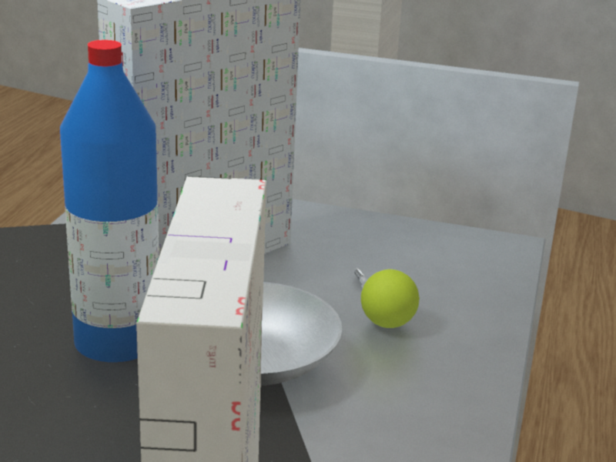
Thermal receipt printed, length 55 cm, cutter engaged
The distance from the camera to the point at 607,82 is 314 cm.
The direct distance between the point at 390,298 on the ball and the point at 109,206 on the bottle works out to 31 cm.
